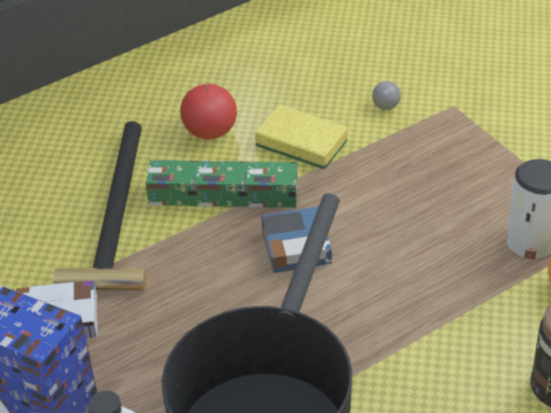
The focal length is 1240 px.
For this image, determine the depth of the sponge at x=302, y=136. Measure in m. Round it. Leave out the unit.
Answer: 1.7
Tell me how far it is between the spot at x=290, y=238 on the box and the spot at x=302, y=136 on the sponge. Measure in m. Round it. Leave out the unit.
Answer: 0.2
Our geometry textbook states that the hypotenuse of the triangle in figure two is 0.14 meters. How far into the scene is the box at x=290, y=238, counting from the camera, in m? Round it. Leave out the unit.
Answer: 1.6
